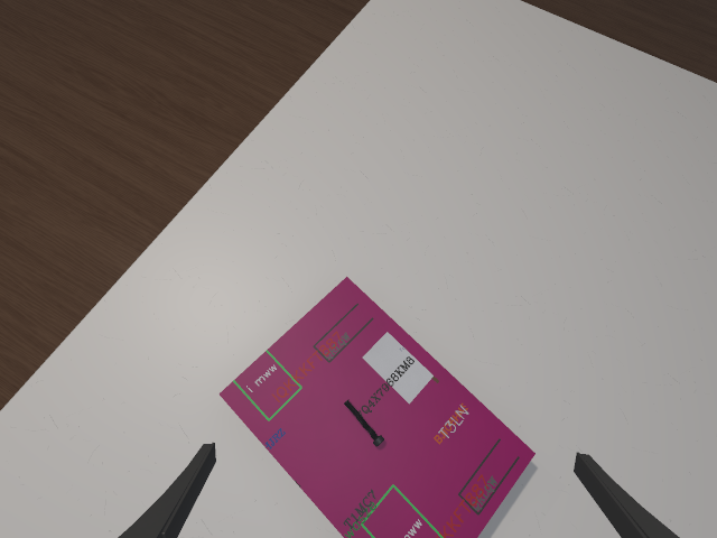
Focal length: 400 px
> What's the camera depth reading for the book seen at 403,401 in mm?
347 millimeters.
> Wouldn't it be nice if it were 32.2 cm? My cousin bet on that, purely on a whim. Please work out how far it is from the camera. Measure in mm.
347 millimeters.
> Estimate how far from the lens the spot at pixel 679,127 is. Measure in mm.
546 millimeters.
